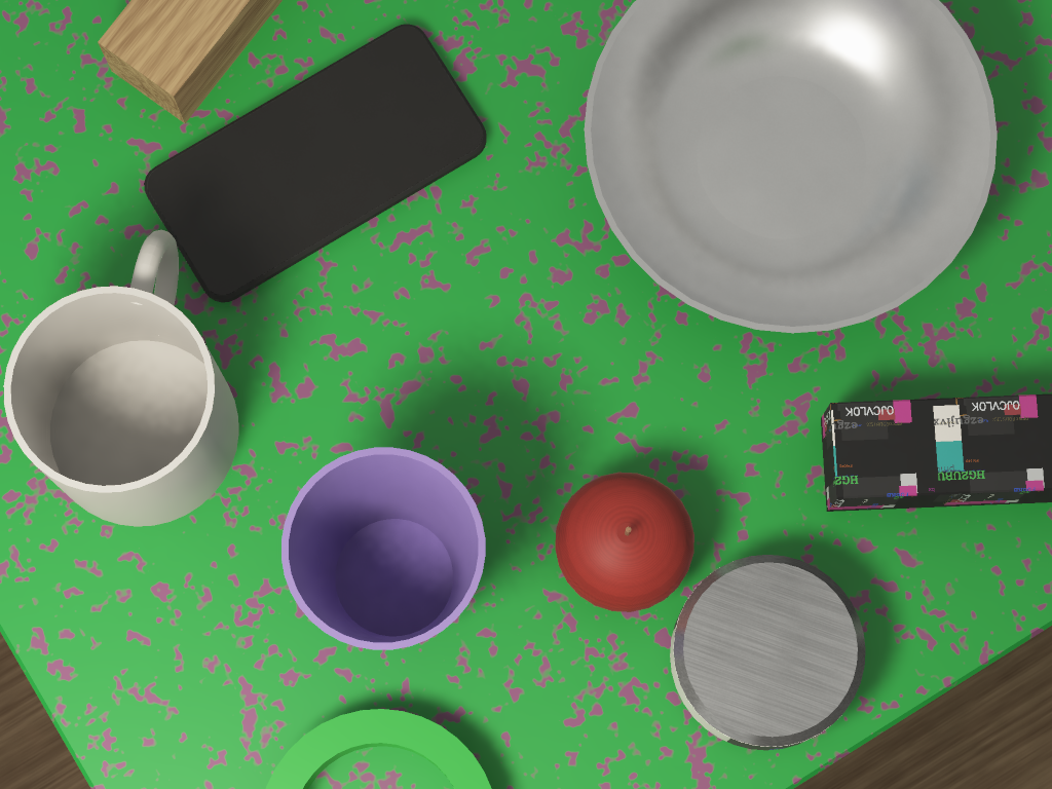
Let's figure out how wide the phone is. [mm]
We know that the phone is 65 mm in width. 65
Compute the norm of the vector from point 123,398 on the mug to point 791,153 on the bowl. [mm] 291
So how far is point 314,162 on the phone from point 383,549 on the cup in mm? 162
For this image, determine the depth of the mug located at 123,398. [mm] 1040
